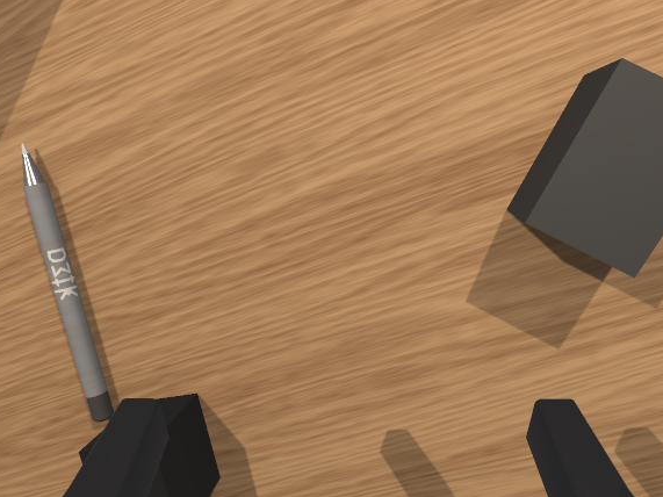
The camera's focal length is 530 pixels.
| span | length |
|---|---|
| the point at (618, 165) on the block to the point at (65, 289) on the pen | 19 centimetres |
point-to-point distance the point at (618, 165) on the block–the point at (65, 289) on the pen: 19 centimetres
